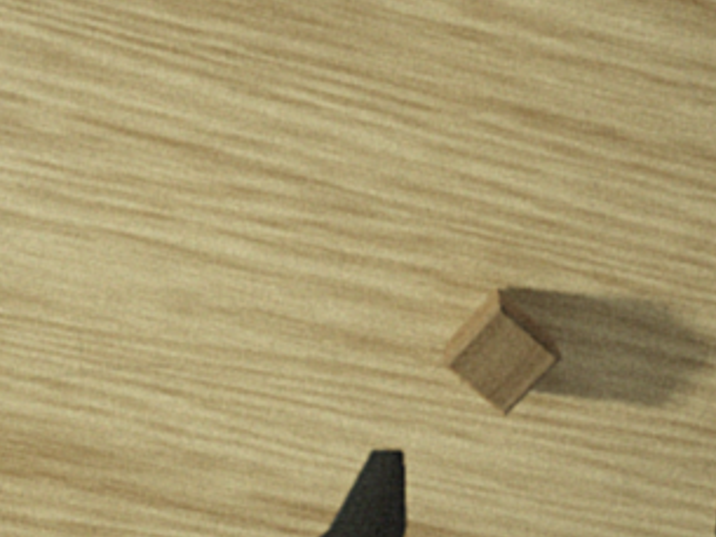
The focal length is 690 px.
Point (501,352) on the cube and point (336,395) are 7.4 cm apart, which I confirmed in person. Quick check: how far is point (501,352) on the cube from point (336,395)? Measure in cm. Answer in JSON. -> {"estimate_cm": 7.4}
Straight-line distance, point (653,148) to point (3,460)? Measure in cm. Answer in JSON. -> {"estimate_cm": 27.8}
